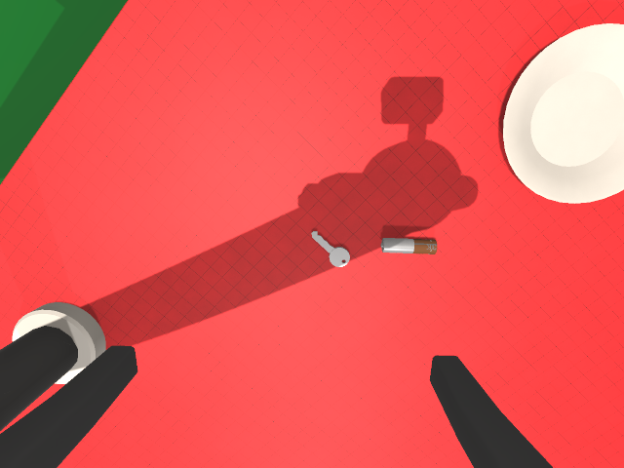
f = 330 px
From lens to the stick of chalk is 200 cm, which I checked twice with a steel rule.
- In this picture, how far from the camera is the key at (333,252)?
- 32.4 cm
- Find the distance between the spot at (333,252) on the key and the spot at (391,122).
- 13.2 cm
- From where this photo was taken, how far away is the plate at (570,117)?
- 28.5 cm
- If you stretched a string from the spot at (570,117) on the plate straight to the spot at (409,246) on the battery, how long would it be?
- 17.6 cm
